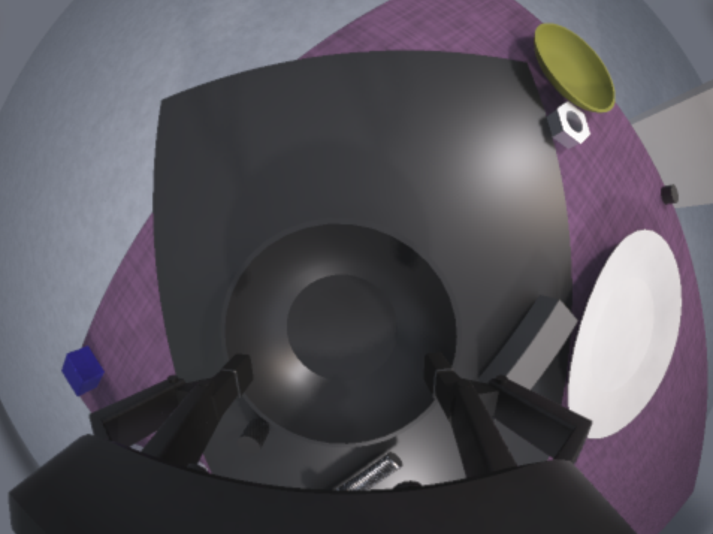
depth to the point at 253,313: 158 mm
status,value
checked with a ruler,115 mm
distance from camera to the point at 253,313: 115 mm
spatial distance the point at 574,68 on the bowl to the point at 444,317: 199 mm
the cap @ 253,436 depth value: 117 mm
